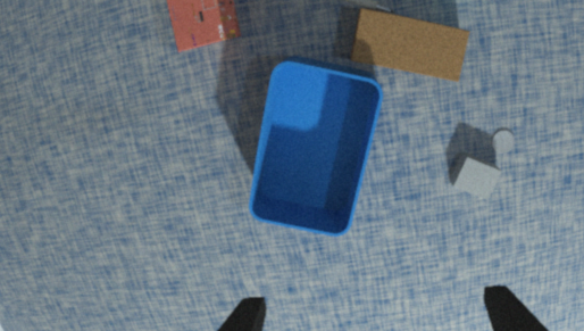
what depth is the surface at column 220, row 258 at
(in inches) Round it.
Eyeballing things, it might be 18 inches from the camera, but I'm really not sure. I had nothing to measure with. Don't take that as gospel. Maybe 20 inches.
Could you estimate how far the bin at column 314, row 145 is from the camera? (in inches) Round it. The depth is 18 inches.
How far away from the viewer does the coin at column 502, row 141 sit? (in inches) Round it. Around 17 inches.
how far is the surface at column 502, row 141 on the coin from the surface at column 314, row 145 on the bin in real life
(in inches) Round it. I'd say 7 inches.
